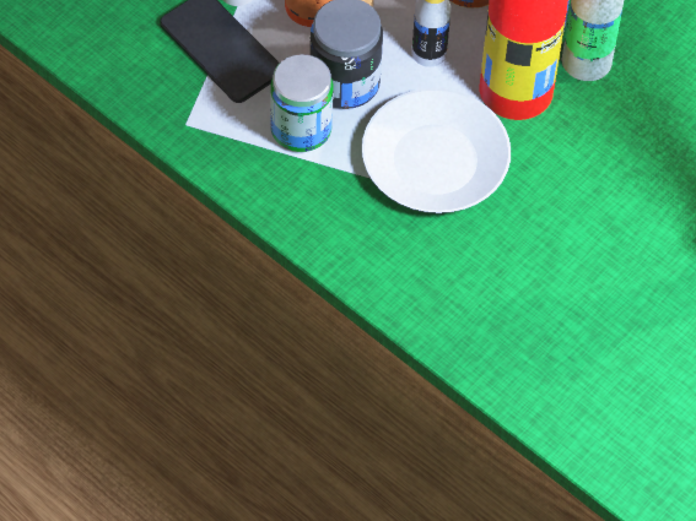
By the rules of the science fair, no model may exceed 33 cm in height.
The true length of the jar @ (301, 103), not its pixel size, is 12 cm.
